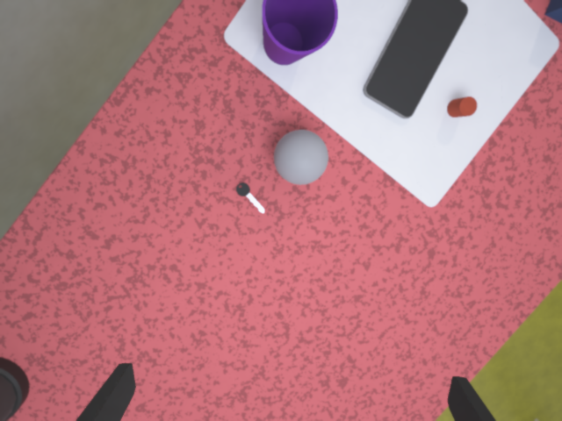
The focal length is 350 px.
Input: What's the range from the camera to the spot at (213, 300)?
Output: 486 mm
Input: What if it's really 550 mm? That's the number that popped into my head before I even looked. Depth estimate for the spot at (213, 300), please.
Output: 486 mm
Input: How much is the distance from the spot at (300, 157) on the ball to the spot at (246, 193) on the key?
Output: 99 mm
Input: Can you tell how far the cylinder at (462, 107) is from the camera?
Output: 452 mm
